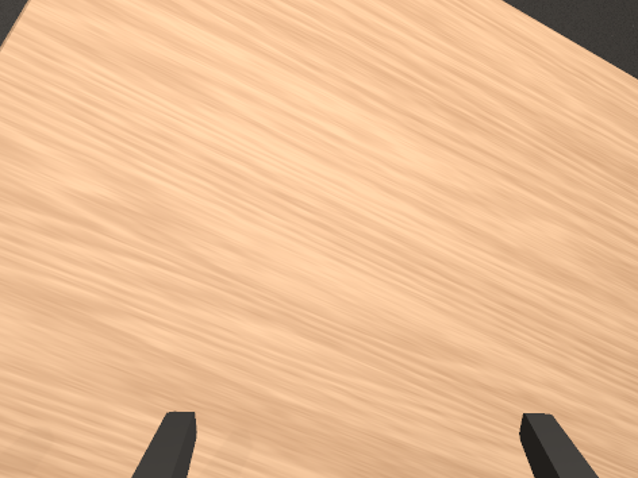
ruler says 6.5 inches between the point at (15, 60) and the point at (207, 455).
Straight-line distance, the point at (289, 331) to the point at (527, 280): 4.4 inches.
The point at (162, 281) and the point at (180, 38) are 3.9 inches apart.
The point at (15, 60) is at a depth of 8.5 inches.
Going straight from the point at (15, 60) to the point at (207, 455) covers 6.5 inches.
